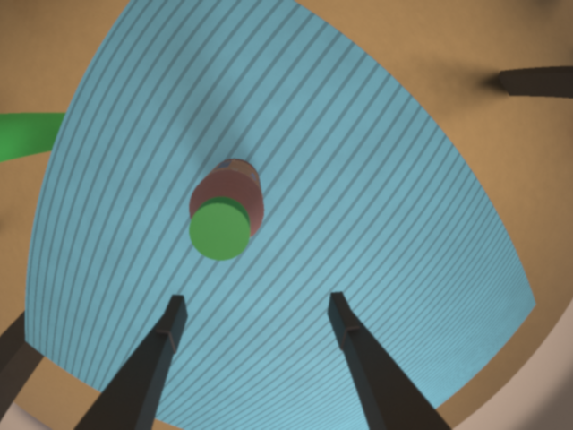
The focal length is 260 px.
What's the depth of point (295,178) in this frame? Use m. 0.239
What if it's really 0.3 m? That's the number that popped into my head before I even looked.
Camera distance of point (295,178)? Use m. 0.239
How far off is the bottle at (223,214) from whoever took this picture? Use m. 0.118
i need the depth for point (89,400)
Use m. 1.257
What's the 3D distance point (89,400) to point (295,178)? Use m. 2.448
